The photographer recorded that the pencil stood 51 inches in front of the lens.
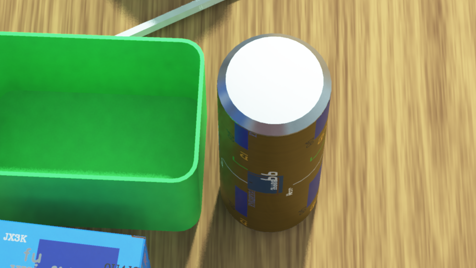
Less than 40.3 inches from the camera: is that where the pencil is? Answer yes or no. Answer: no
